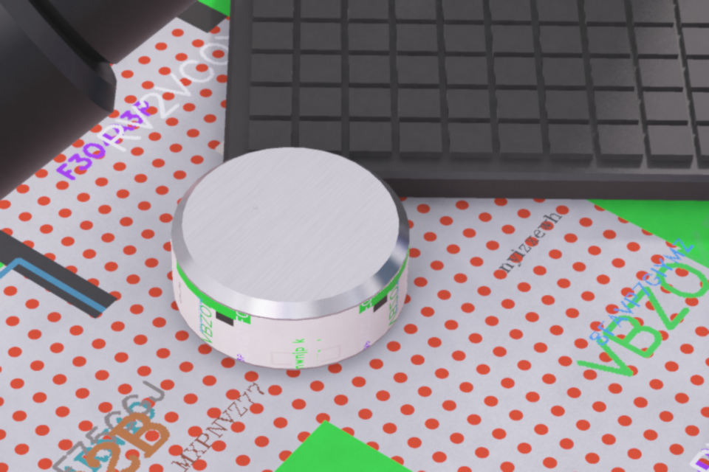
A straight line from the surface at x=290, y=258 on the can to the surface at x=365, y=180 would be 4.8cm long.
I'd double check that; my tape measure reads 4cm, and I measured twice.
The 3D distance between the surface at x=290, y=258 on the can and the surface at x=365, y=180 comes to 4cm.
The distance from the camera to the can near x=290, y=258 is 71.1cm.
